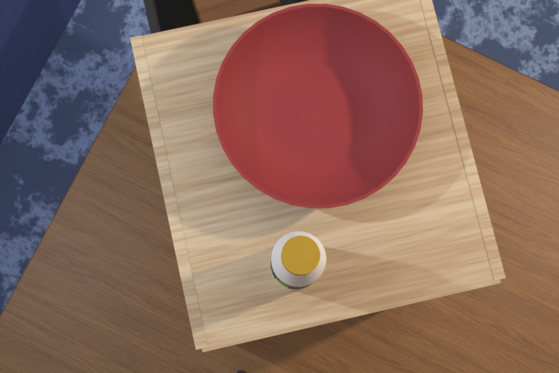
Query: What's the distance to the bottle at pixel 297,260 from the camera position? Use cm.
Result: approximately 67.4cm
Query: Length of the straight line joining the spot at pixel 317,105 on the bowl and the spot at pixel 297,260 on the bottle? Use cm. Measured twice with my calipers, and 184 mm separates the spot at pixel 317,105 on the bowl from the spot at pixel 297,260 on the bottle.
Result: 18.4cm
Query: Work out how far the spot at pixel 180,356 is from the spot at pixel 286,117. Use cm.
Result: approximately 54.4cm
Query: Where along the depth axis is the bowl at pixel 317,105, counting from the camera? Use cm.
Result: approximately 77.1cm
